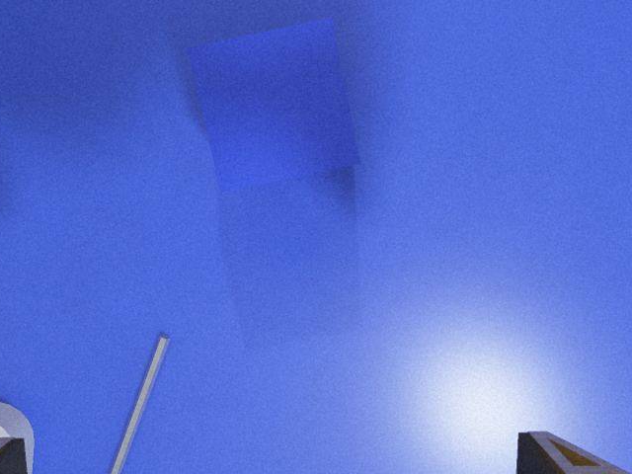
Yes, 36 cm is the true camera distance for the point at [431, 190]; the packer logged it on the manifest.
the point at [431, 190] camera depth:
36 cm.
